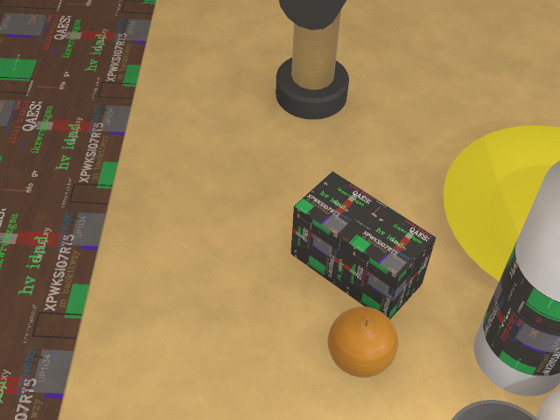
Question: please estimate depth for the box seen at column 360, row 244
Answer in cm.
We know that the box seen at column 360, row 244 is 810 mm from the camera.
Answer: The answer is 81 cm.

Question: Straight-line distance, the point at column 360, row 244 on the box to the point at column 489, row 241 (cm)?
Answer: I get 19.1 cm.

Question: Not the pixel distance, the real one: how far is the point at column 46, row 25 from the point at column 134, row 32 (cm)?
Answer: It comes to 28.2 cm.

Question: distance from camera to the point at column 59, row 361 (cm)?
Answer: 178.8 cm from the camera.

